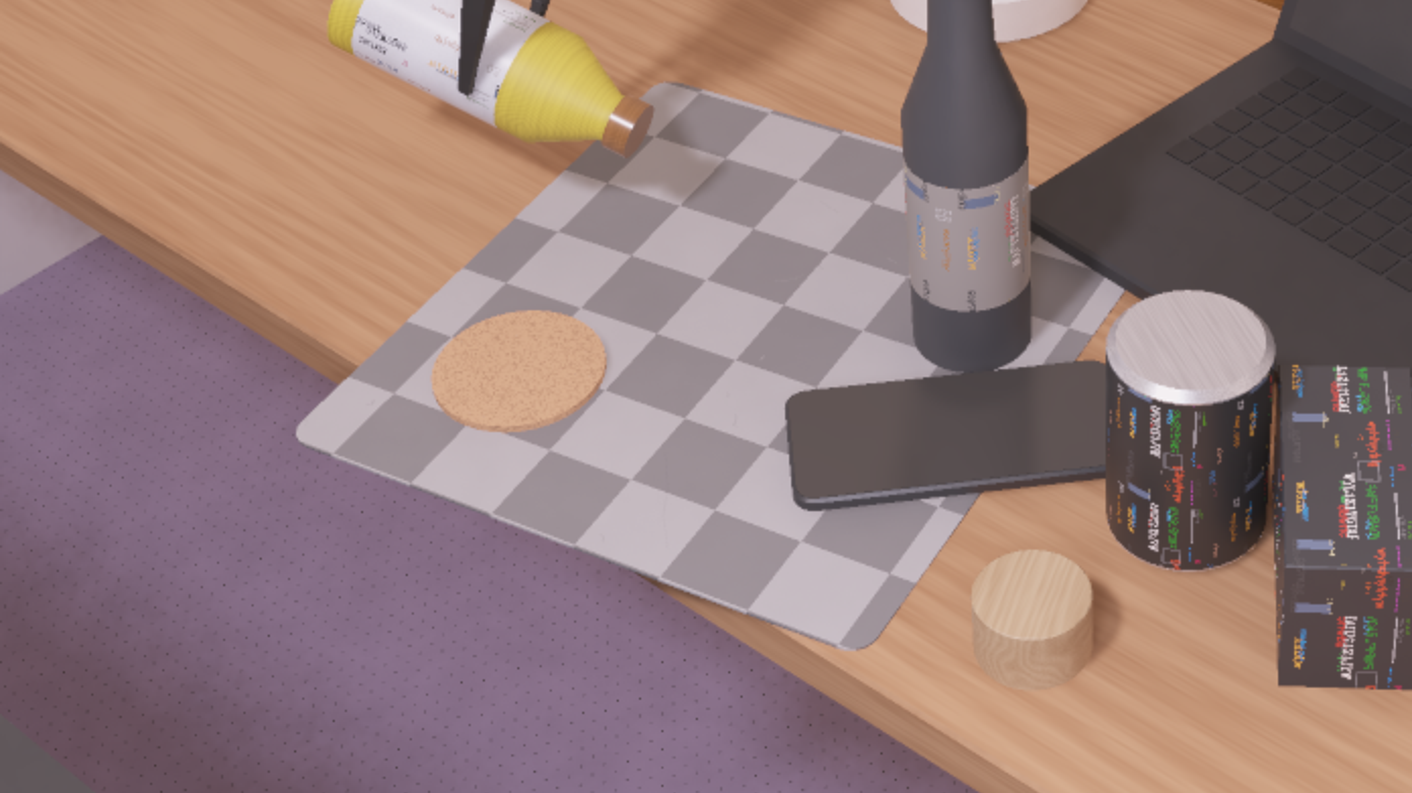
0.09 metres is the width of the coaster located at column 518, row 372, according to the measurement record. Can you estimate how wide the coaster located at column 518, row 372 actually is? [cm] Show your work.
True span = 9.0 cm (given)
No estimate is needed, so the answer is 9.0 cm.
